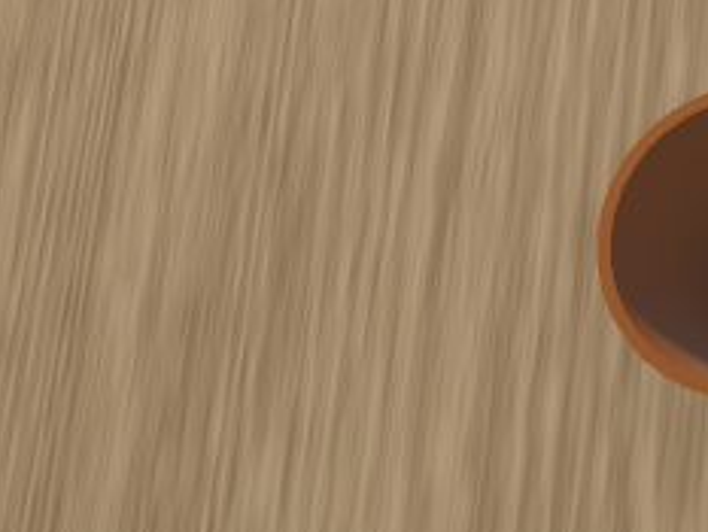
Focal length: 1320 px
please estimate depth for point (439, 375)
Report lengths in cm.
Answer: Approximately 37 cm.
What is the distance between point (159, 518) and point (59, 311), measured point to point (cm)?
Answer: About 7.8 cm apart.
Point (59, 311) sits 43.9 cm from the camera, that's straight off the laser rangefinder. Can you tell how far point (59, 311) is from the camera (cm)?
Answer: It's 43.9 cm.
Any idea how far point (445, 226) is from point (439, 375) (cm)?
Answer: It comes to 4.3 cm.
